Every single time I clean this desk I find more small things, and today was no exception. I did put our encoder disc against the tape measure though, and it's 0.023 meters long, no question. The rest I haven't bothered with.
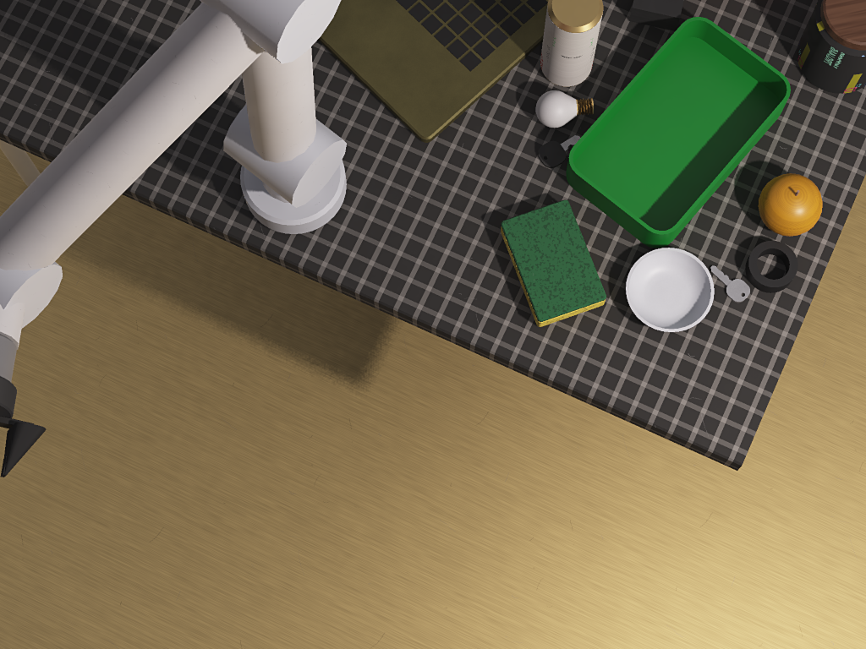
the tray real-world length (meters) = 0.22
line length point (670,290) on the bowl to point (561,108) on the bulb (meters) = 0.21
